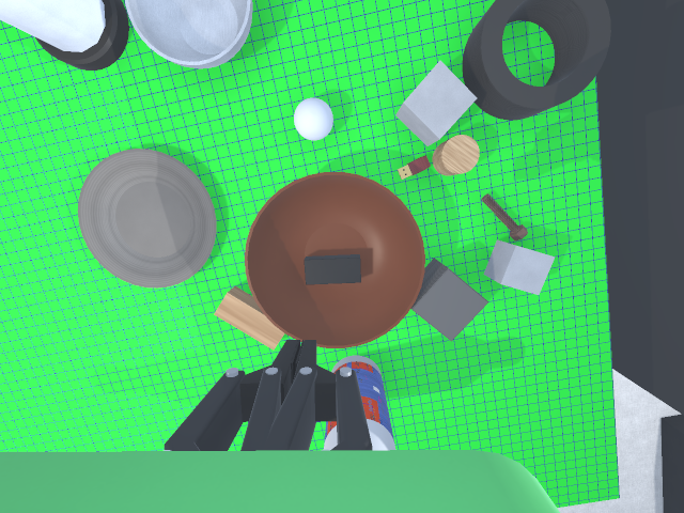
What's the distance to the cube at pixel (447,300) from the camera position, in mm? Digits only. 324
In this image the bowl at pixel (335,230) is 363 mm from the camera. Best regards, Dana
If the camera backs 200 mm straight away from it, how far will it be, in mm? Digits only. 563
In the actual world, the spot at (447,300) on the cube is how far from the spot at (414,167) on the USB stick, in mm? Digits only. 144
